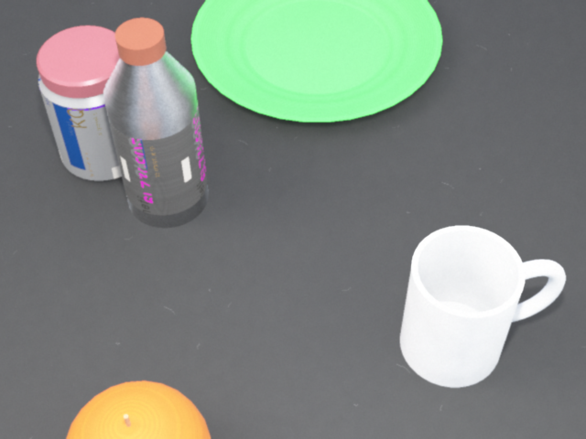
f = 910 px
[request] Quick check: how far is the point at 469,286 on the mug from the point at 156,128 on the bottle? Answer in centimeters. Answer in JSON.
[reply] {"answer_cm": 22.9}
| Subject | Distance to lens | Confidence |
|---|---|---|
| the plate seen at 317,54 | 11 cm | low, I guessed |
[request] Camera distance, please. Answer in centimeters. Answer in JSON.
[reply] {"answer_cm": 77.6}
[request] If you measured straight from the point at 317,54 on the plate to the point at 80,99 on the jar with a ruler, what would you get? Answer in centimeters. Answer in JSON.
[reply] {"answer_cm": 23.2}
